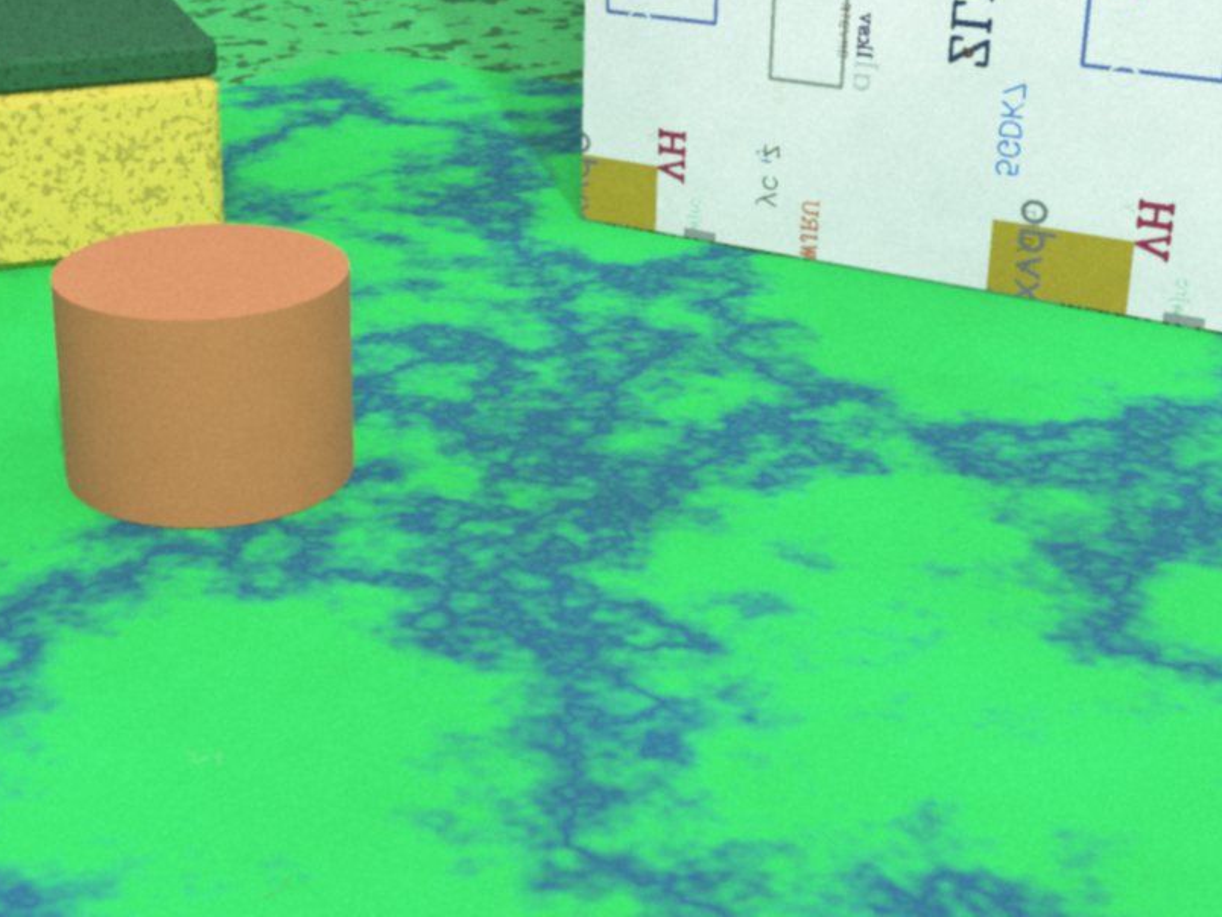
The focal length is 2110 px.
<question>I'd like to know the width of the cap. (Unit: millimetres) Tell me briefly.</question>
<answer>About 37 mm.</answer>
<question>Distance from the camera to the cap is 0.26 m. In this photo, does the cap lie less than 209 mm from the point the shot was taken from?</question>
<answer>Nope.</answer>
